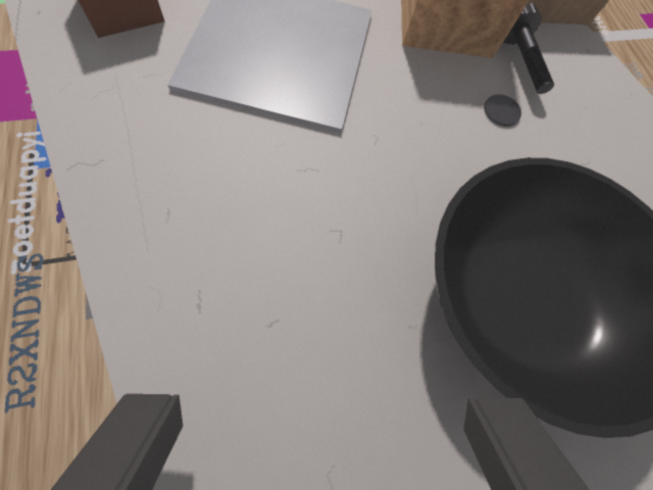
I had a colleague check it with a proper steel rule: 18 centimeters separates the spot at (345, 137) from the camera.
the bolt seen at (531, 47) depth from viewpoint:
19.7 centimeters
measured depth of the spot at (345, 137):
18 centimeters
